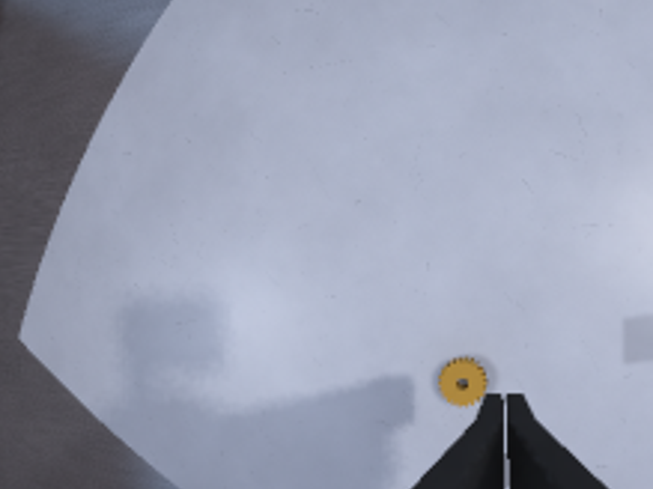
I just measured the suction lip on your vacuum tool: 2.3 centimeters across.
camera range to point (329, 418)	28.5 centimeters.
